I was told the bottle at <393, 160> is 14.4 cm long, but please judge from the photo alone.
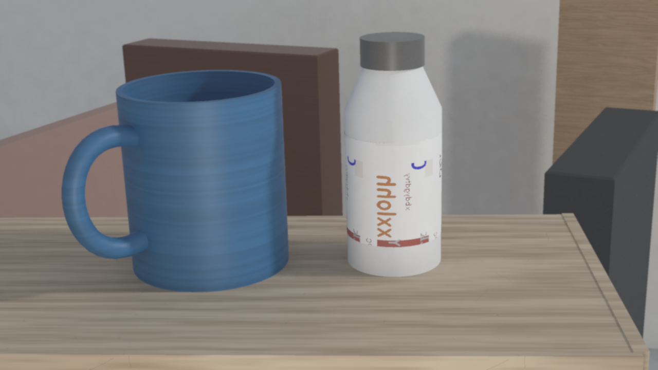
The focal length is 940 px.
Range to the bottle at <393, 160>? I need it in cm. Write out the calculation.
Real span ≈ 11.4 cm
Endpoints: (393, 32), (393, 276)
Span in pixels = 276 − 32 = 244 px
Depth = focal length × real span ÷ span in pixels = 940 × 11.4 ÷ 244 = 43.9 cm
